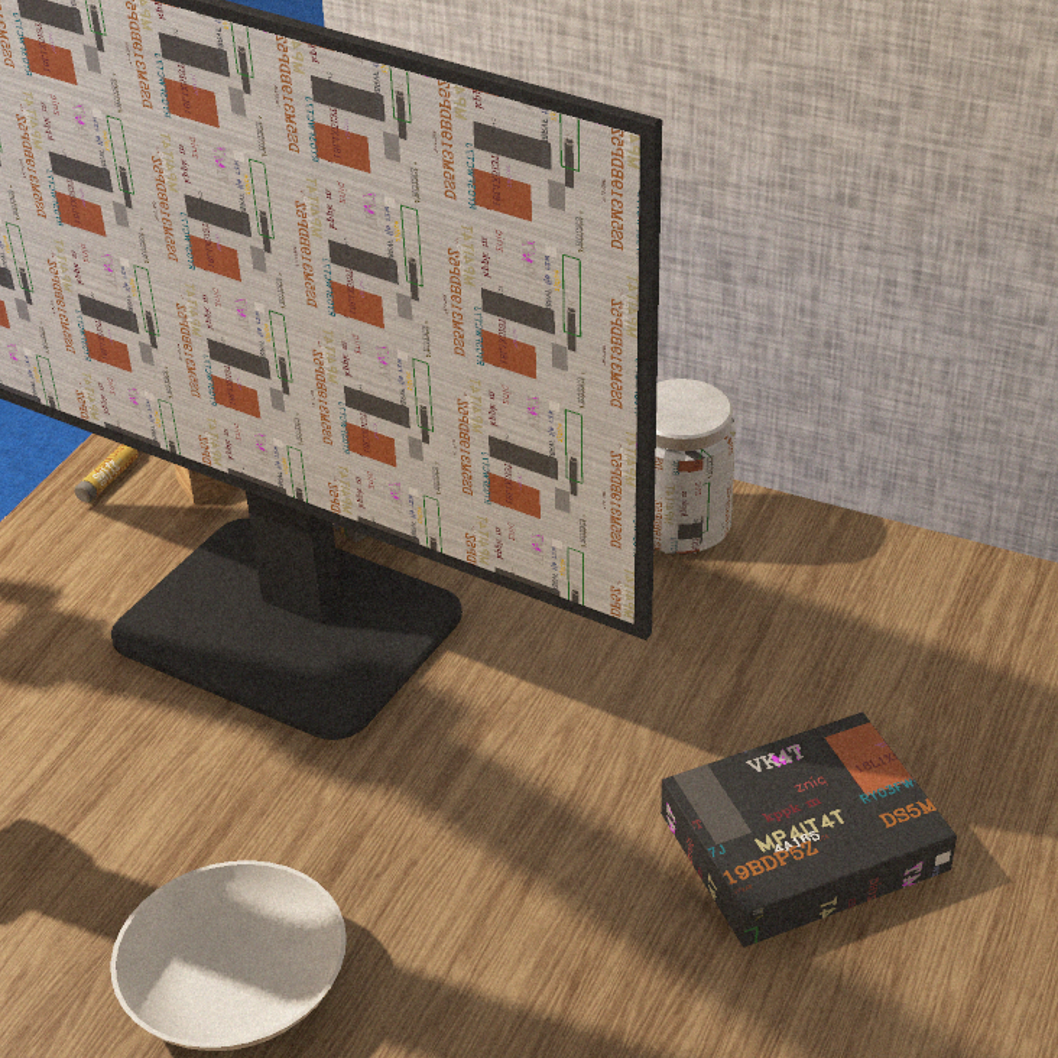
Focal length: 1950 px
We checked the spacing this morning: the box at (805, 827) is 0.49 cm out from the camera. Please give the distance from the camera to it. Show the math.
0.49 cm can't be right, so I'll go by the picture.
Physical size ≈ 16.0 cm
Edge pixels: (693, 867), (915, 783)
Size in the image = √((915 - 693)² + (867 - 783)²) = 237 px
Depth = focal length · physical size / size in the image = 1950 · 16.0 / 237 = 131.6 cm
